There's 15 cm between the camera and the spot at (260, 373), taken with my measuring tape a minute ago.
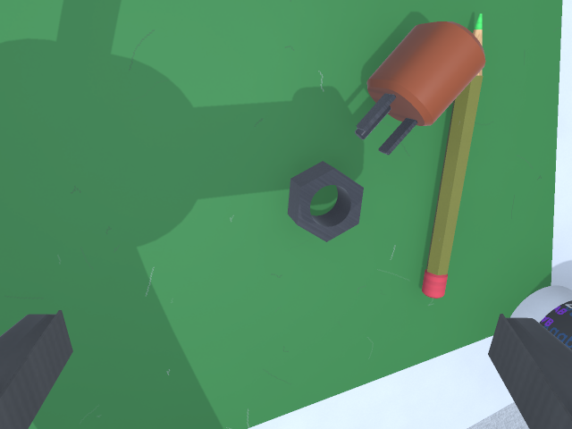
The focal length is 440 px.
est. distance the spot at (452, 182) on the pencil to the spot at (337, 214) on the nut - 3.9 cm
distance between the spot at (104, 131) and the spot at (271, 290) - 6.8 cm
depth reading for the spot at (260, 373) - 15 cm
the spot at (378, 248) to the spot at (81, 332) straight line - 9.5 cm
